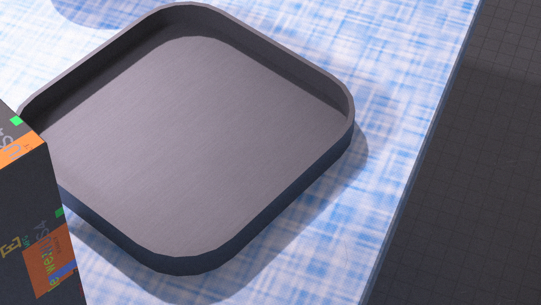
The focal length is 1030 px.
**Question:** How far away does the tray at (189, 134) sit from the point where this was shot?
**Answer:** 81.6 cm

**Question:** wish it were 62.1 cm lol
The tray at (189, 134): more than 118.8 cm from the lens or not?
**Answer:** no

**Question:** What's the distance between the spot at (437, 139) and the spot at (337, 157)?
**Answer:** 85.1 cm

